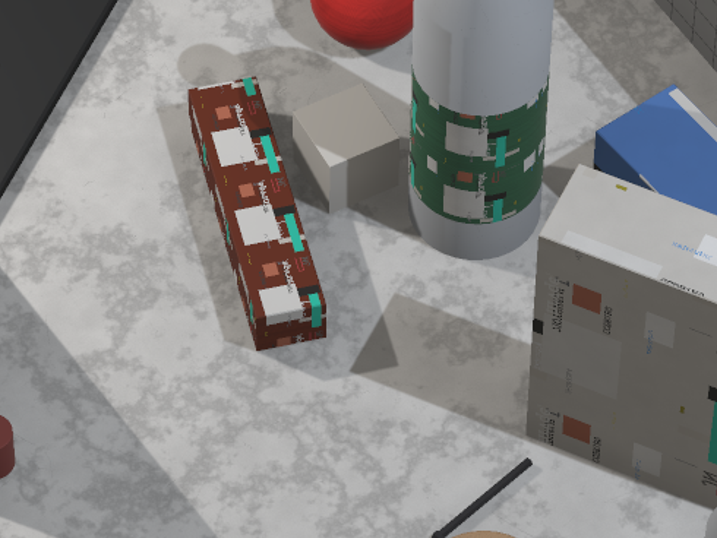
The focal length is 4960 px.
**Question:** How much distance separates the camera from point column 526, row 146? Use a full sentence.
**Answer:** The z-distance from the camera to point column 526, row 146 is 318 cm.

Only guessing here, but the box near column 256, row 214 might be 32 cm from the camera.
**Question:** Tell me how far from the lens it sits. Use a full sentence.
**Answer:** The depth of the box near column 256, row 214 is 323 cm.

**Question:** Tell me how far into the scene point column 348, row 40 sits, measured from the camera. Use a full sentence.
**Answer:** Point column 348, row 40 sits 333 cm from the camera.

